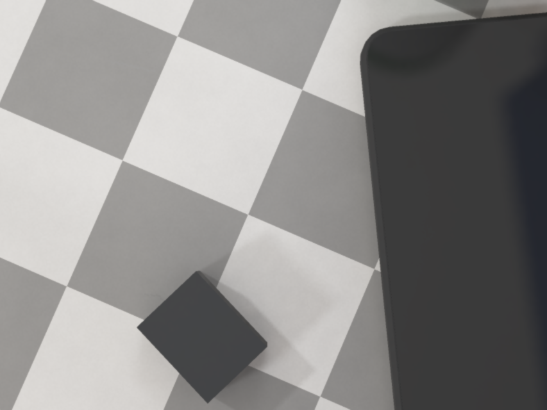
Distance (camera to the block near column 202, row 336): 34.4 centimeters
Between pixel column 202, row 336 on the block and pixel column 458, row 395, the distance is 9.6 centimeters.
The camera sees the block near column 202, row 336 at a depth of 34.4 centimeters.
